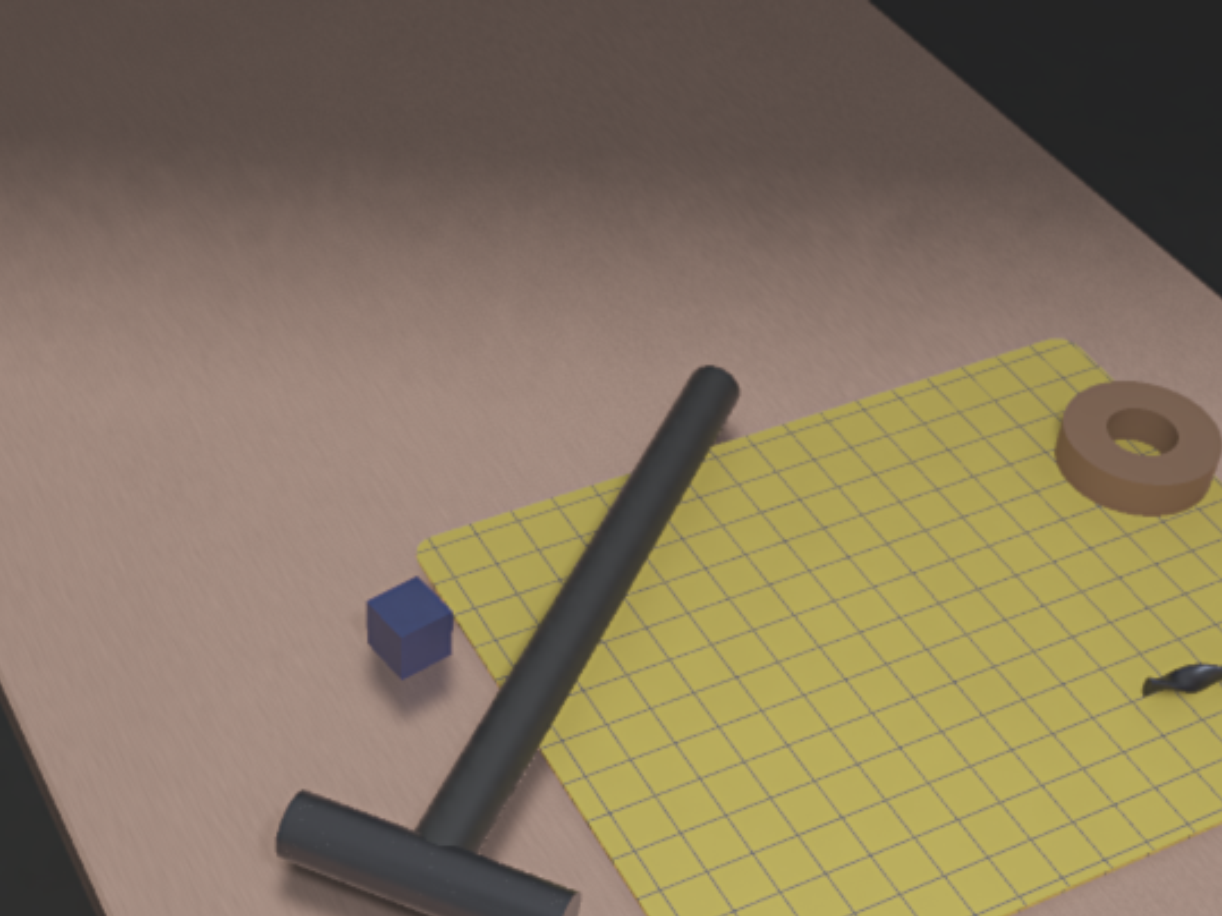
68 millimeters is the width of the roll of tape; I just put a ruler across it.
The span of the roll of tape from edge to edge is 68 millimeters.
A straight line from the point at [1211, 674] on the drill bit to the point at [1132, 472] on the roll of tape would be 110 millimeters long.
